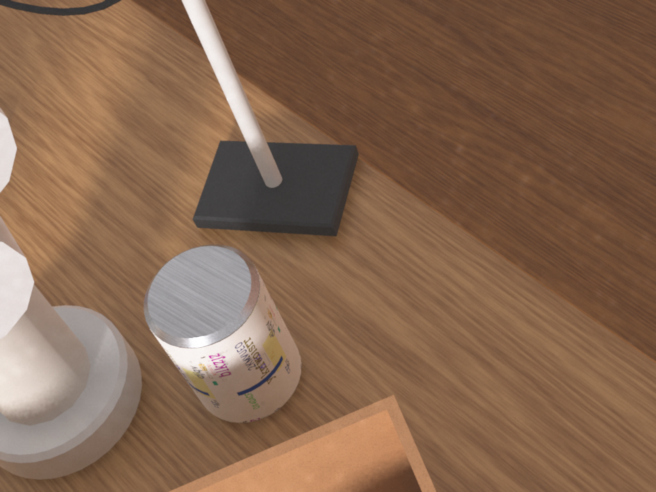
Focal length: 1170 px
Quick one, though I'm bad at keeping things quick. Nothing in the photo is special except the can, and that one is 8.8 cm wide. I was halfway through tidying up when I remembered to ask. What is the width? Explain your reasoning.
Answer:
Real size ≈ 8.8 cm (from the question)
No estimate is needed, so the answer is 8.8 cm.
